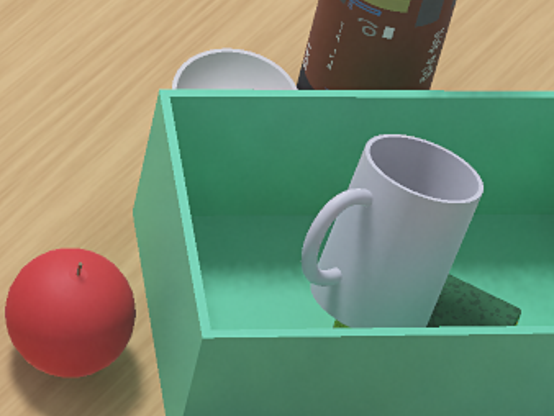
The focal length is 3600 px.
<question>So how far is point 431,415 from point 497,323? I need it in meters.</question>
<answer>~0.09 m</answer>
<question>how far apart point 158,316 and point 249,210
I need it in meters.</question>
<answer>~0.13 m</answer>
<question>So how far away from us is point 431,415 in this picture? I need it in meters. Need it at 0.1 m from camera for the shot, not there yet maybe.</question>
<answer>~2.24 m</answer>
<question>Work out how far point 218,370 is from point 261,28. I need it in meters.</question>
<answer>~0.39 m</answer>
